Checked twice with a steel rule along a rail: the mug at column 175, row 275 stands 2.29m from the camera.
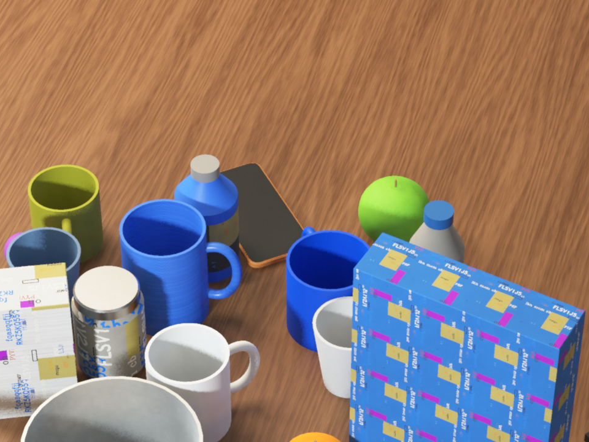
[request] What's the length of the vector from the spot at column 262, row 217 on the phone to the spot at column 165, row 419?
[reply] 0.37m
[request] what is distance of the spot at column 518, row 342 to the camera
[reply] 1.96m
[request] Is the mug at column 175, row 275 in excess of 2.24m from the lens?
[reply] Yep
